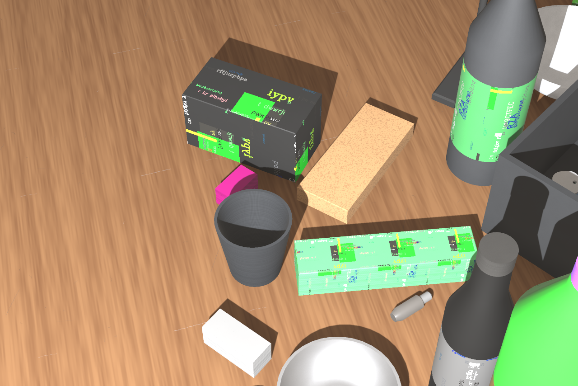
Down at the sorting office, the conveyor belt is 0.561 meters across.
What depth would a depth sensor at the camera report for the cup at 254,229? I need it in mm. 1021 mm from the camera.
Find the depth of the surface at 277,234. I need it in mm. The depth is 1009 mm.
